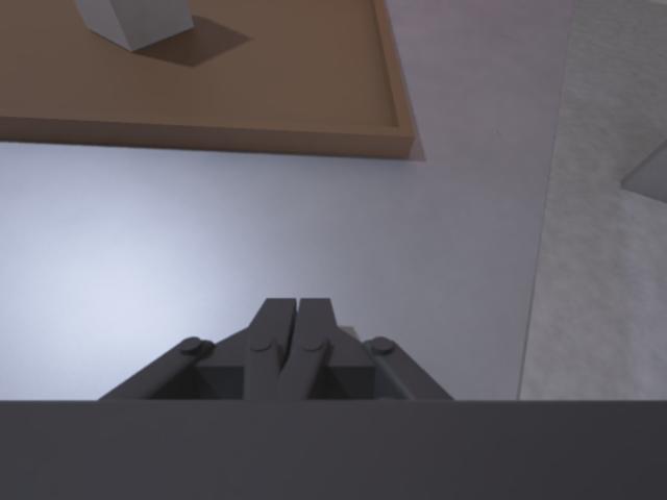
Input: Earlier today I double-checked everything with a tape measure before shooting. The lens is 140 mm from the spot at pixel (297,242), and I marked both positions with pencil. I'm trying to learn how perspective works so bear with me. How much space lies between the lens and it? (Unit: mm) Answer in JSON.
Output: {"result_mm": 140}
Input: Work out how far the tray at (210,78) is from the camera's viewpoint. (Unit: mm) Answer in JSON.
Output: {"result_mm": 201}
